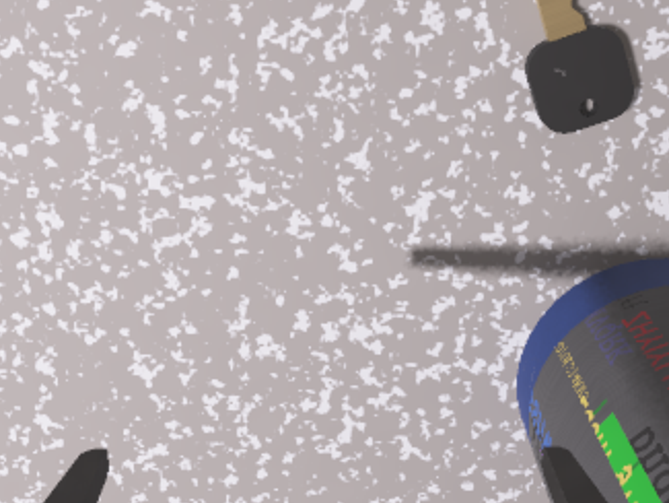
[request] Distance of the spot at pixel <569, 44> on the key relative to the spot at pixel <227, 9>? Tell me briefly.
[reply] They're about 75 mm apart.
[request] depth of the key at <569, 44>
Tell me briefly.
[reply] Looks like 176 mm.
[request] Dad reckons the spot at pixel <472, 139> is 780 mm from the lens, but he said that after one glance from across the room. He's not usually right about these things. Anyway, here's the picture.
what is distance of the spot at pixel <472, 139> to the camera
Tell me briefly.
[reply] The camera is 188 mm from the spot at pixel <472, 139>.
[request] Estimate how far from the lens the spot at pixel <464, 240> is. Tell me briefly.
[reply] Roughly 198 mm.
